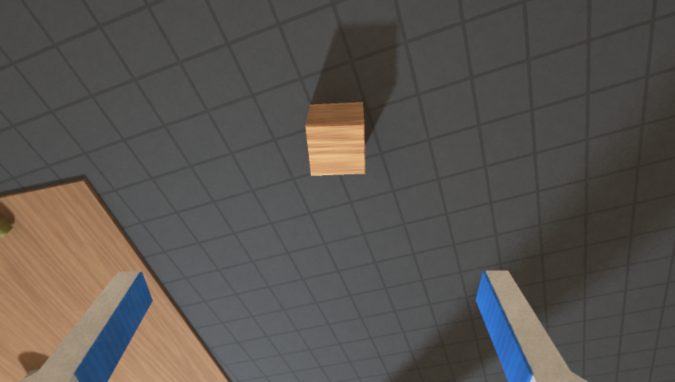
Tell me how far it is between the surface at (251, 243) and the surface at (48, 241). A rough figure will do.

16 centimetres

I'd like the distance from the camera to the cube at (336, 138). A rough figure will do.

20 centimetres

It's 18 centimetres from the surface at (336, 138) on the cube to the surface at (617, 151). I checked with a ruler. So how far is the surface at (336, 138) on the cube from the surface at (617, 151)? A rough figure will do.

18 centimetres

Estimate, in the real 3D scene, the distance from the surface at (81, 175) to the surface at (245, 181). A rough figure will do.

11 centimetres

